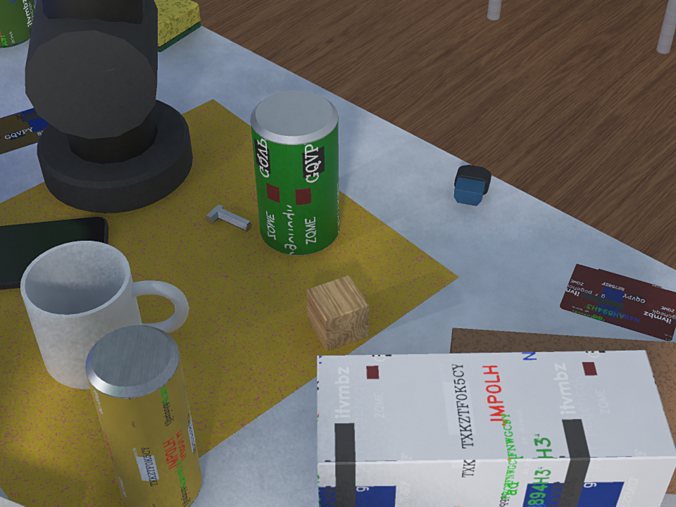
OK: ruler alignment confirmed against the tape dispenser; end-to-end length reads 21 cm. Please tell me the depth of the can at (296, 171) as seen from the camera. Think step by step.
True size ≈ 13.2 cm
Edges: (294, 90), (296, 255)
Apparent size = √((296 − 294)² + (255 − 90)²) = 165 px
Focal length ≈ 1000 px
Distance = focal length × true size / apparent size = 1000 × 13.2 / 165 = 80.0 cm
